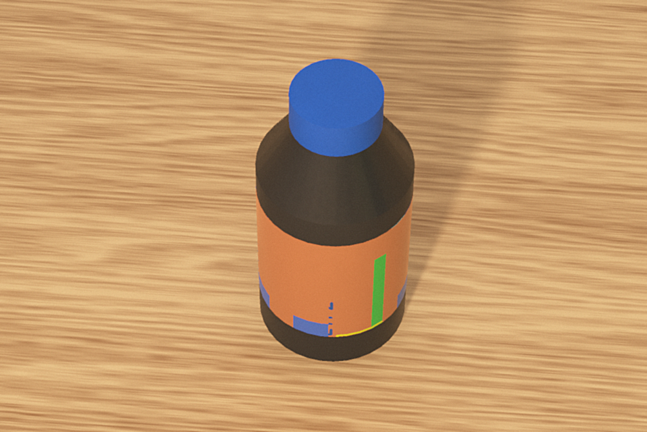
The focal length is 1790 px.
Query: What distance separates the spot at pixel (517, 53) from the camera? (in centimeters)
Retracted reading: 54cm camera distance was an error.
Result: 72.4 centimetres
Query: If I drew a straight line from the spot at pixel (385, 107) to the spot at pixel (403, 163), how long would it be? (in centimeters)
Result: 12.9 centimetres
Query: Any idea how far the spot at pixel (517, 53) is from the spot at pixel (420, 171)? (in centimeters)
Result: 7.5 centimetres
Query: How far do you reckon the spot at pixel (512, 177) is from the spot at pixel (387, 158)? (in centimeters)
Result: 12.3 centimetres
